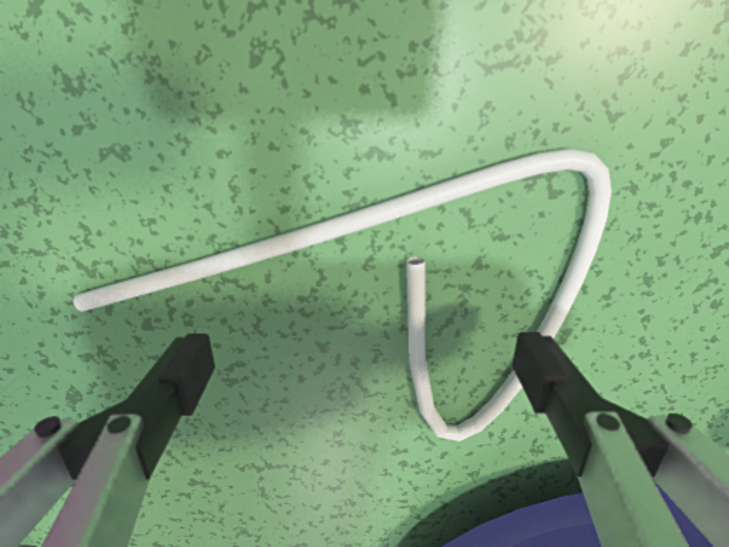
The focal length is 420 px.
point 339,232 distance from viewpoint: 5.1 inches
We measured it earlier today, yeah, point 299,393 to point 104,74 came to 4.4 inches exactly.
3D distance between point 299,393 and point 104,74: 4.4 inches
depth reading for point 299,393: 6 inches
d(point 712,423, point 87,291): 8.9 inches
